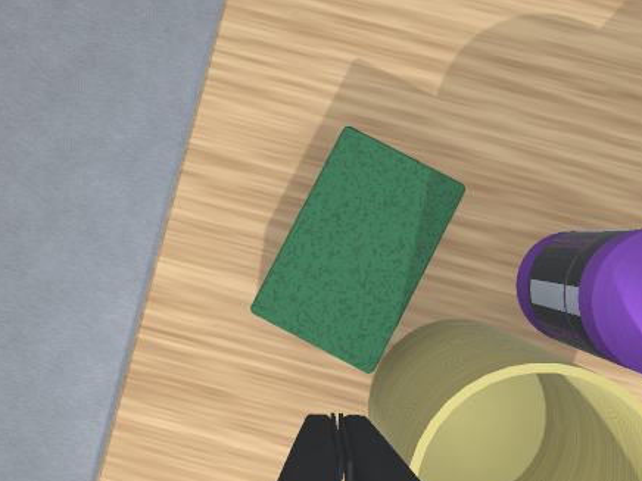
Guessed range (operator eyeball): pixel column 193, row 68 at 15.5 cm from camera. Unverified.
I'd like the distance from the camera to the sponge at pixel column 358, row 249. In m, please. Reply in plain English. 0.263 metres or so.
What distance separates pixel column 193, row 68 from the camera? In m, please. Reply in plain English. Close to 1.02 metres.
